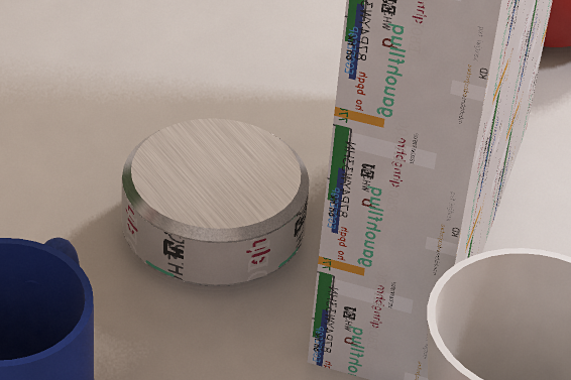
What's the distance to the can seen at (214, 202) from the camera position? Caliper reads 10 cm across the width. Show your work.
Physical size = 10.0 cm (given)
Edges: (122, 199), (307, 204)
Size in pixels = sqrt((307 - 122)**2 + (204 - 199)**2) = 185 px
Focal length ~ 1810 px
Distance from the camera = focal length * physical size / size in pixels = 1810 * 10.0 / 185 = 97.8 cm
